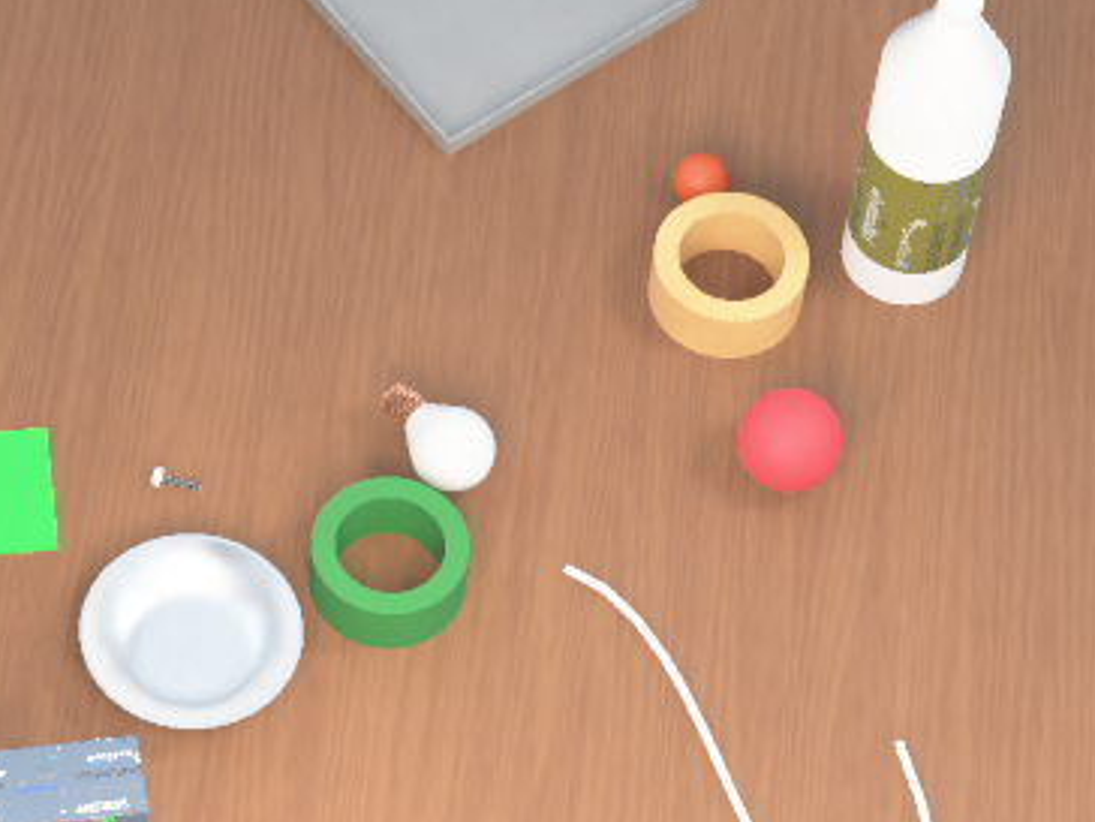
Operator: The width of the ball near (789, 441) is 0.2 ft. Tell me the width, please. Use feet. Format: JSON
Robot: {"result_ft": 0.2}
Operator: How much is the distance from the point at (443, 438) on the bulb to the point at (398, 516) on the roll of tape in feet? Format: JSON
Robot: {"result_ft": 0.2}
